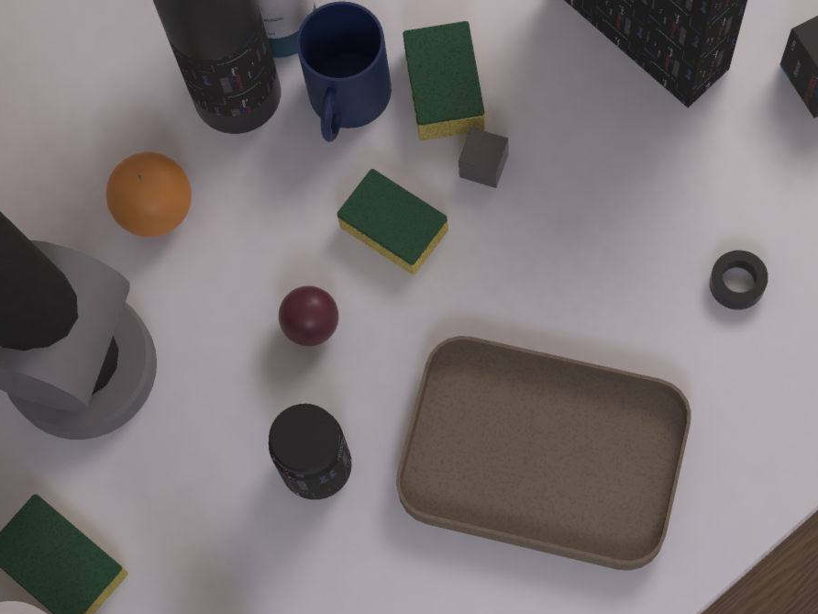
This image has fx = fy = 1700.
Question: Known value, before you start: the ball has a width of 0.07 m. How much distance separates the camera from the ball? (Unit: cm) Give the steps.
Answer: Actual size: about 7.0 cm (as stated)
Opposite edges: (287, 295), (329, 337)
Size in pixels = sqrt((329 - 287)^2 + (337 - 295)^2) = 59 px
Depth = focal length * actual size / size in pixels = 1700 * 7.0 / 59 = 201.7 cm
